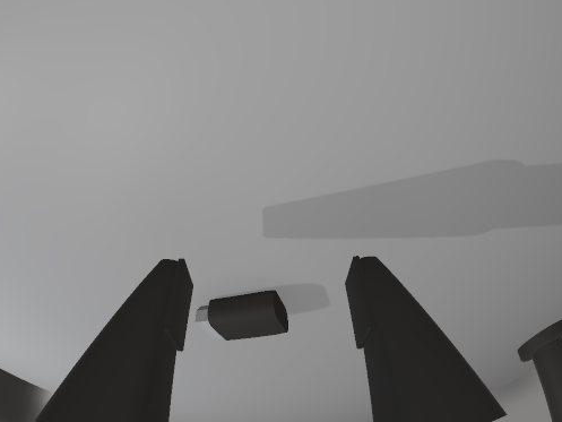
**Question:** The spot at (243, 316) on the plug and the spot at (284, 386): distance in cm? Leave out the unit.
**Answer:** 19.2

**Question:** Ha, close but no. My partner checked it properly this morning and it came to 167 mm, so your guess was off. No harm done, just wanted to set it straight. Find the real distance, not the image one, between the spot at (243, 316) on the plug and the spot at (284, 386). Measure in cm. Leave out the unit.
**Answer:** 16.7

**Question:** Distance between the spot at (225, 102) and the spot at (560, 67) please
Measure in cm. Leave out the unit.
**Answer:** 11.5

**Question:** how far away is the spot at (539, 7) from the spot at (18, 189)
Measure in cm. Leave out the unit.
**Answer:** 19.7

